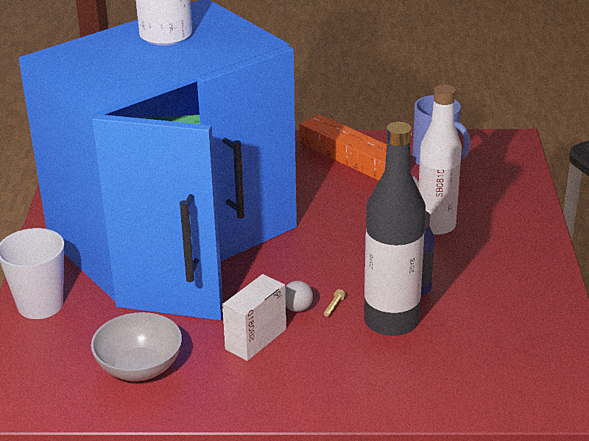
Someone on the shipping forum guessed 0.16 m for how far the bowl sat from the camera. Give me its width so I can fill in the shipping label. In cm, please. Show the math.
Depth ≈ 154.1 cm
Opposite edges: (91, 346), (180, 346)
Size in the image = 180 - 91 = 89 px
Focal length ≈ 1190 px
Real size = depth × size in the image / focal length = 154.1 × 89 / 1190 = 11.5 cm
